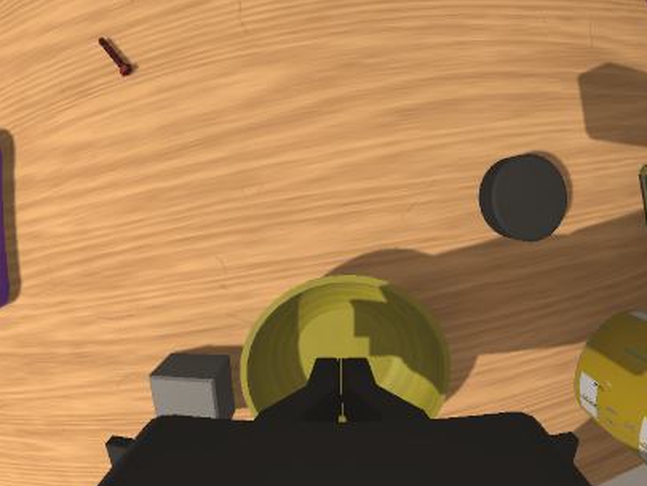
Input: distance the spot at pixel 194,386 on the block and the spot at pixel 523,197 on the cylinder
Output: 17.6 centimetres
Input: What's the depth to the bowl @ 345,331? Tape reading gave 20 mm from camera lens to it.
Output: About 19.9 centimetres, going by the photo. Is 20 mm a typo?
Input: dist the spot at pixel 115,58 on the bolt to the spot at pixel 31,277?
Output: 13.7 centimetres
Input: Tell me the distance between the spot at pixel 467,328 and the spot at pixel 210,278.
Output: 13.6 centimetres
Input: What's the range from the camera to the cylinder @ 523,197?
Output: 17.5 centimetres
